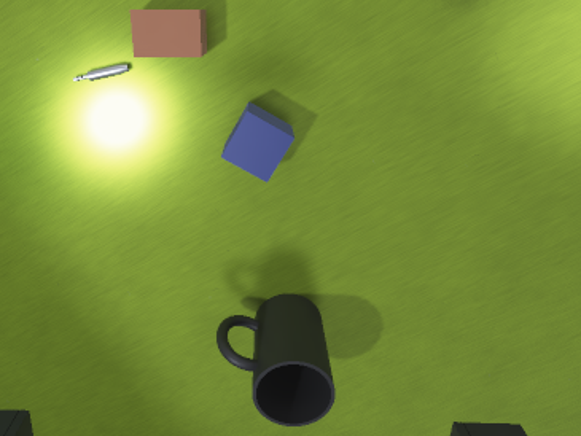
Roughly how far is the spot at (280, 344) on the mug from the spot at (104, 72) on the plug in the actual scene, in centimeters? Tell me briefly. 26.2 cm or so.
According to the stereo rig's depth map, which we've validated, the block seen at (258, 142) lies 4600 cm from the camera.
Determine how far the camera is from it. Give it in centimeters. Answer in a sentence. It looks closer to 36.4 cm, so I'd double-check that 4600 cm.
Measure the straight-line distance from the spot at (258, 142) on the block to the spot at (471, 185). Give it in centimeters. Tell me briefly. Just about 19.5 cm.
